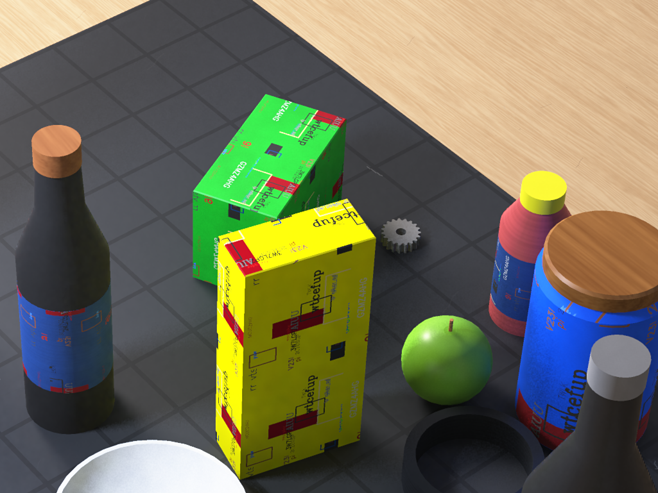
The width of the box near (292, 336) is 0.1 metres.
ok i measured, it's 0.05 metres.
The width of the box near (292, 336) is 0.05 metres.
